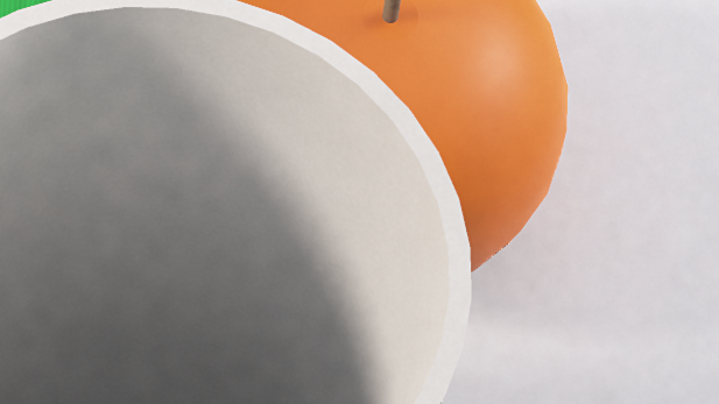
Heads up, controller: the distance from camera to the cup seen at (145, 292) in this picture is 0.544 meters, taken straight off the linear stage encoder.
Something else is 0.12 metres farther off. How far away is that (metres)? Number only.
0.664
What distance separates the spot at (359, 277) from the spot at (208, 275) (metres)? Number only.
0.029
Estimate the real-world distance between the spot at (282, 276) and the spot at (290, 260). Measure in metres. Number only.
0.004
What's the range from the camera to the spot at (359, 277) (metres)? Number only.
0.517
